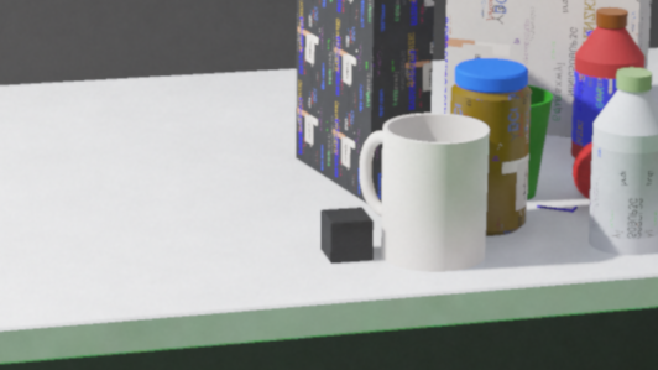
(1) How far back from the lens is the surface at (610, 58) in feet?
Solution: ~8.4 feet
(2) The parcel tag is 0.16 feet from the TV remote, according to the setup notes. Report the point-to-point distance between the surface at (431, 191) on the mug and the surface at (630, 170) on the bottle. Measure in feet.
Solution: ~0.6 feet
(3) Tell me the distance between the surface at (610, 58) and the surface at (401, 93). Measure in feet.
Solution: ~0.8 feet
